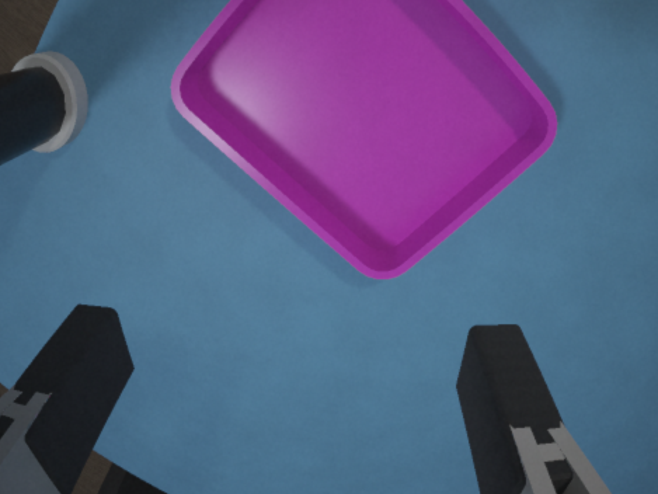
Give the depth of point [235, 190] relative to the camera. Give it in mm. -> Maybe 367 millimetres.
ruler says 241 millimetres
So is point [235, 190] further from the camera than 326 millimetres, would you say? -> no
